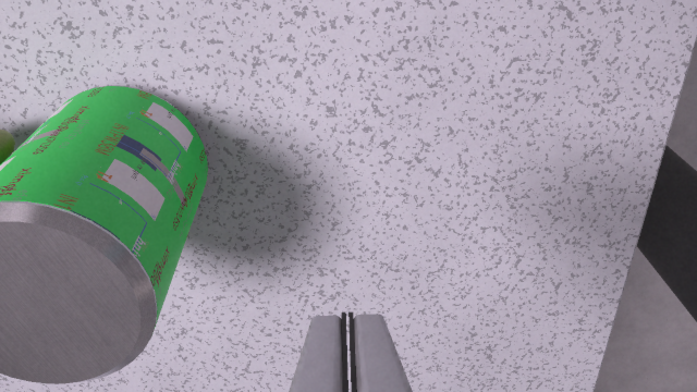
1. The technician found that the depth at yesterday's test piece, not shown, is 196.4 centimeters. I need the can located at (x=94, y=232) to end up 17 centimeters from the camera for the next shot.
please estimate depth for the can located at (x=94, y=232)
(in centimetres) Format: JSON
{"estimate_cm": 18.3}
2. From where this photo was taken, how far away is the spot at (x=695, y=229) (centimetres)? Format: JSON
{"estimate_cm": 51.7}
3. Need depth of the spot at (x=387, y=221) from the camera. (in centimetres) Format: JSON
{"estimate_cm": 31.1}
